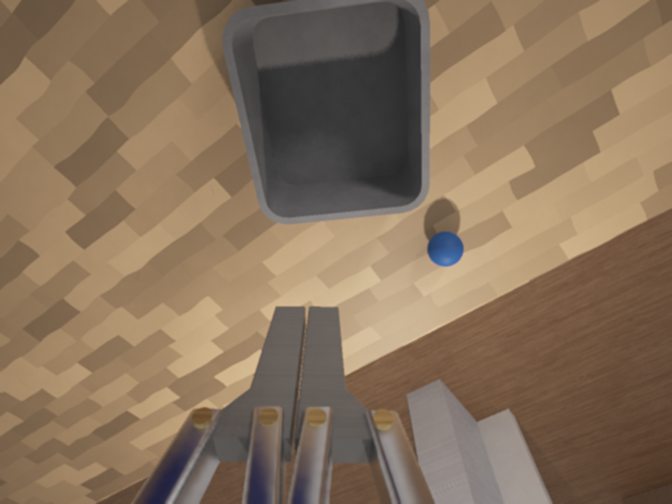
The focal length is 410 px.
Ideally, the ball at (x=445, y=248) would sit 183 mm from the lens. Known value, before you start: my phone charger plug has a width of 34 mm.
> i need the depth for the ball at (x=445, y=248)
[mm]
432 millimetres.
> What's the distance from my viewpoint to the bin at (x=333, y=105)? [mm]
391 millimetres.
